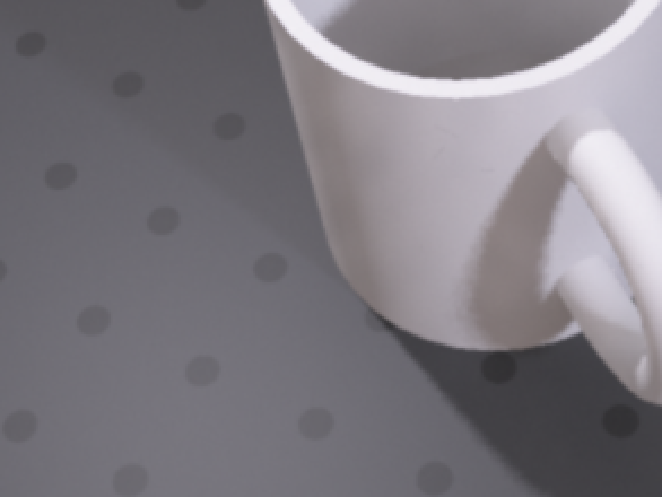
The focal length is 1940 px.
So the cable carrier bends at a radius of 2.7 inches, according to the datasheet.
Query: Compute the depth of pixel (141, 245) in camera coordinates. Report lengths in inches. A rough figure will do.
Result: About 15 inches.
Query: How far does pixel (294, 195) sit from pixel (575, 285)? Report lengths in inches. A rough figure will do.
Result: About 3 inches.
